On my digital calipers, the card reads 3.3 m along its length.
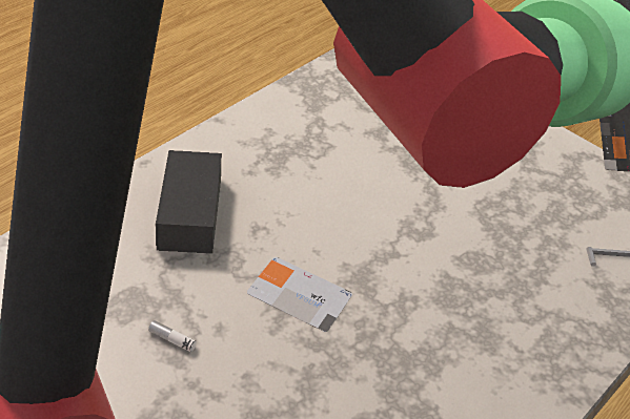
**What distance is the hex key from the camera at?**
38.3 in

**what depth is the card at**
35.6 in

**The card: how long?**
That 3.3 m doesn't fit this picture. I'd estimate 3.3 in.

